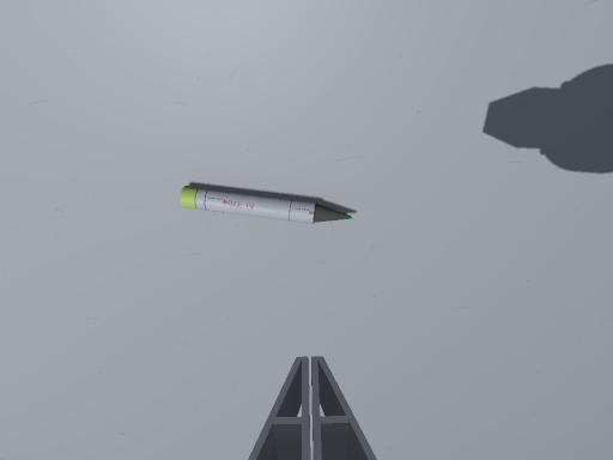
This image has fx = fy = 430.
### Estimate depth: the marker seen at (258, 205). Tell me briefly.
About 11.8 inches from the camera.

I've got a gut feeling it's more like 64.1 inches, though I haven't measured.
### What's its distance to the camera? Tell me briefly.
11.8 inches.

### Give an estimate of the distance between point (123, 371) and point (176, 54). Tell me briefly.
Approximately 14 inches.

